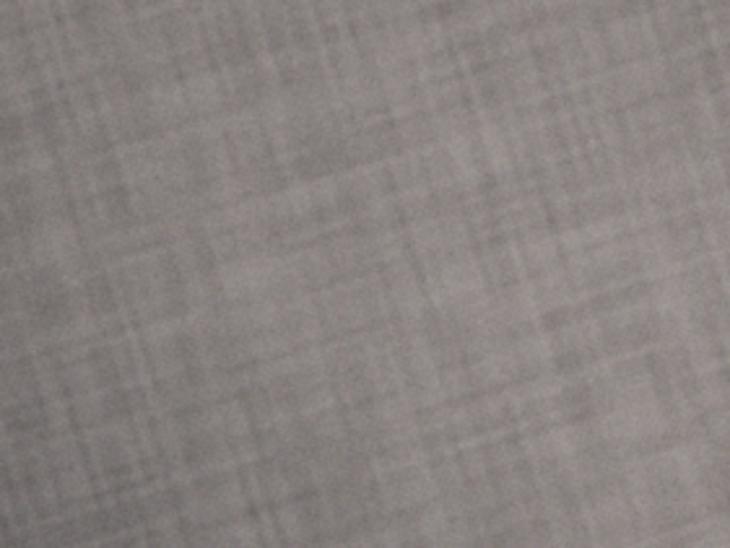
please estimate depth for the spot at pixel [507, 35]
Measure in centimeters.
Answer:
22.8 centimetres
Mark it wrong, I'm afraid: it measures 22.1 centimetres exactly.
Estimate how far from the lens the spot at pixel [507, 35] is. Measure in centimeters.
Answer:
22.1 centimetres
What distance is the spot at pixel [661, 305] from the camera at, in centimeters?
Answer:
21.6 centimetres
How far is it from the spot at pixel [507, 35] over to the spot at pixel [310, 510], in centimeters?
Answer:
10 centimetres
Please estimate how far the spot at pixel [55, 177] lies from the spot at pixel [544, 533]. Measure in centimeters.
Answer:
11.7 centimetres
